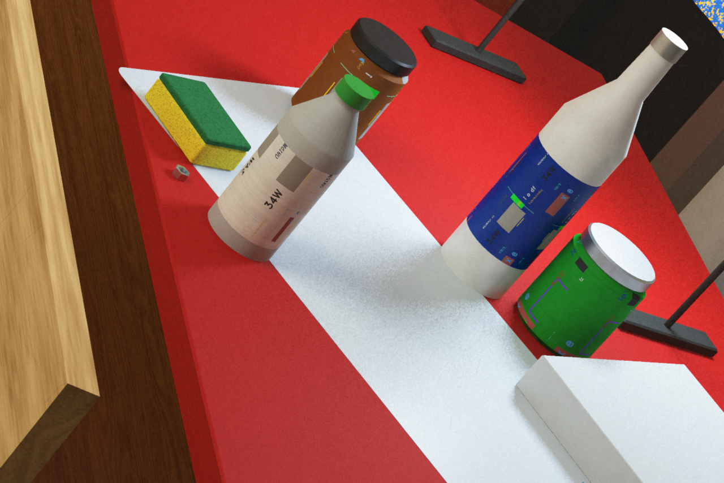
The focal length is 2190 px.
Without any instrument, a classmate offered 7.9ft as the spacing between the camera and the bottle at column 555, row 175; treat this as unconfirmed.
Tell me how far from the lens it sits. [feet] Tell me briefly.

Approximately 6.6ft.

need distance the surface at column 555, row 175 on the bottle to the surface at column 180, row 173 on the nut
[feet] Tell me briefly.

~1.2ft

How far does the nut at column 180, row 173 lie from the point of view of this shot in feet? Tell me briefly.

Approximately 6.1ft.

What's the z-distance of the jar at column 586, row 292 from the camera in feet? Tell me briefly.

It's about 6.7ft away.

